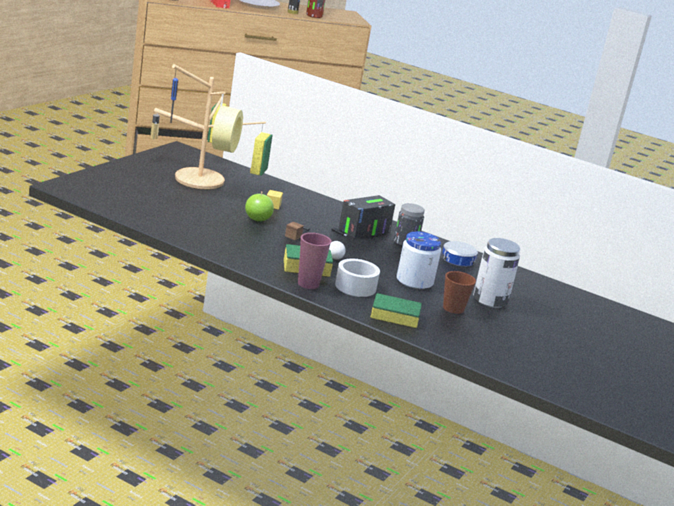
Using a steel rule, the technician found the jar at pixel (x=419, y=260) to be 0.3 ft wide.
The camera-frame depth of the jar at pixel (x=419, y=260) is 8.6 ft.
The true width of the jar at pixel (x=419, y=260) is 0.3 ft.
